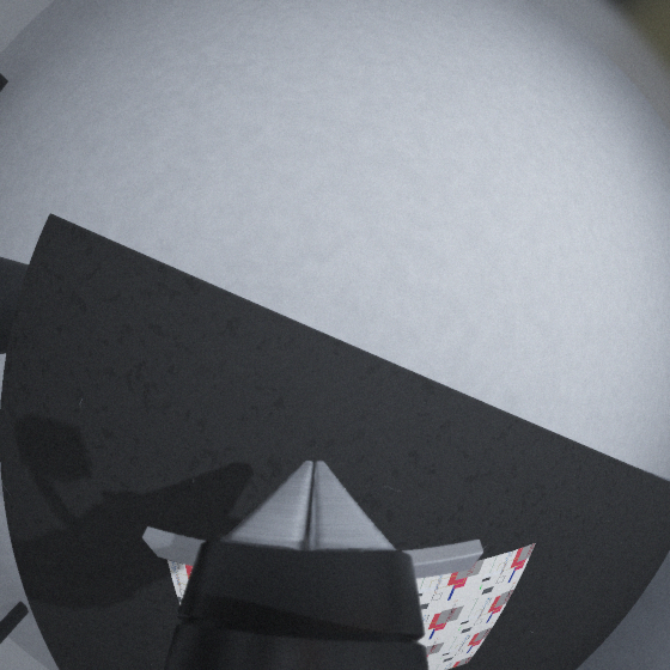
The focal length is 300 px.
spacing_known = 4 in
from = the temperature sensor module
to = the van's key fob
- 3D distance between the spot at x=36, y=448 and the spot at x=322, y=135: 42 in
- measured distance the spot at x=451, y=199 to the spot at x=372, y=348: 23 in
